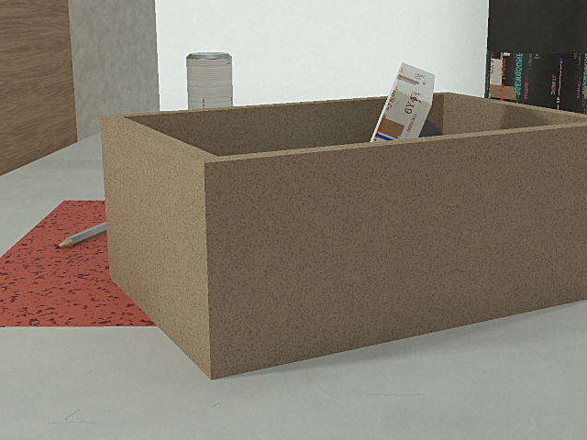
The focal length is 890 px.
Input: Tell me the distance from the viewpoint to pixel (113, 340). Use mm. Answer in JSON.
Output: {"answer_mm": 540}
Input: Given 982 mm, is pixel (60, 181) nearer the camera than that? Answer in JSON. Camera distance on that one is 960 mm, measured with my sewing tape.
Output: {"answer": true}
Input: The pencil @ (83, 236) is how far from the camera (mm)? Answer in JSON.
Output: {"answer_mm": 718}
